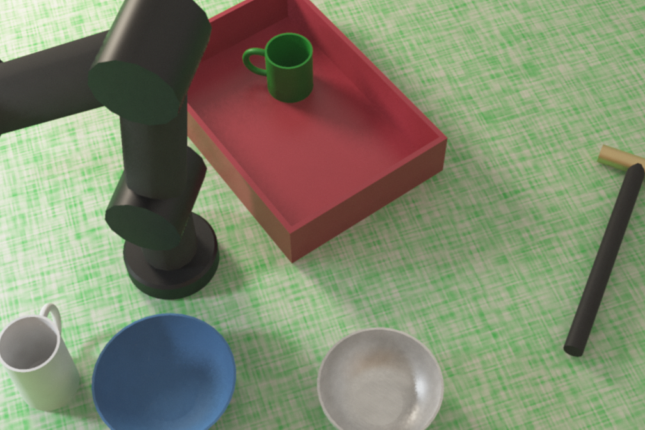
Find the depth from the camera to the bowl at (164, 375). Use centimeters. 130 centimetres
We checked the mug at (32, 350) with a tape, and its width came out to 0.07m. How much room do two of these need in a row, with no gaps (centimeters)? 14 centimetres
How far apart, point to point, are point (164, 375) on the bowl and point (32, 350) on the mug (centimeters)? 16 centimetres
